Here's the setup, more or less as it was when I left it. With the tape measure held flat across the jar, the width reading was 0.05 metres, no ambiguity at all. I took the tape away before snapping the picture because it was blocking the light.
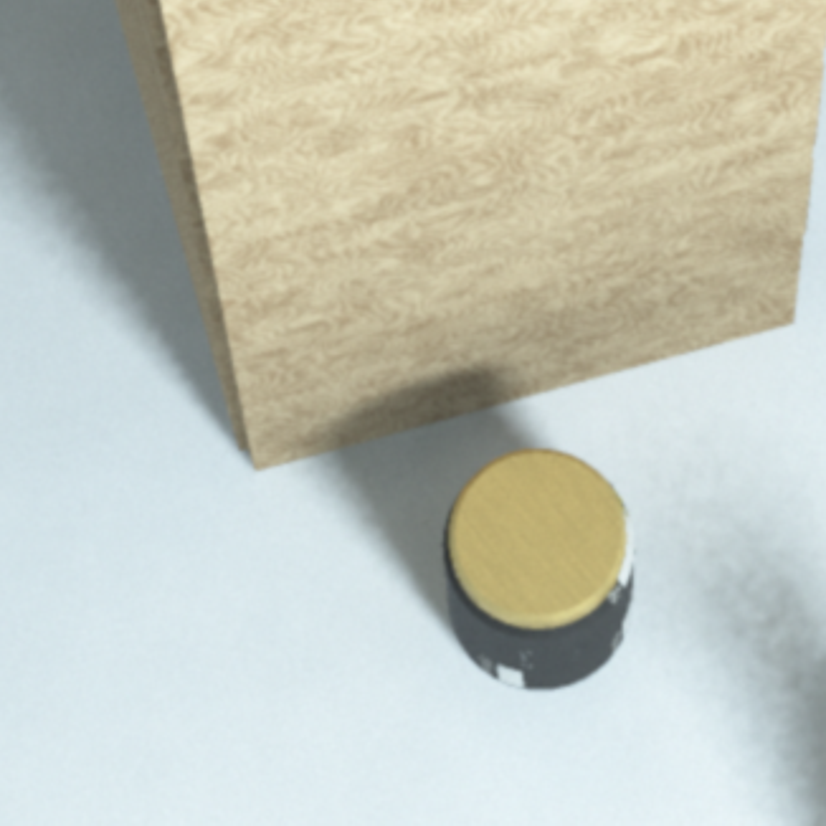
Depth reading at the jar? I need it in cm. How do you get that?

Actual size = 5.0 cm (your figure)
Edge pixels: (444, 570), (632, 570)
Size in pixels = 632 - 444 = 188 px
Focal length ≈ 7900 px
Depth = focal length * actual size / size in pixels = 7900 * 5.0 / 188 = 210.1 cm
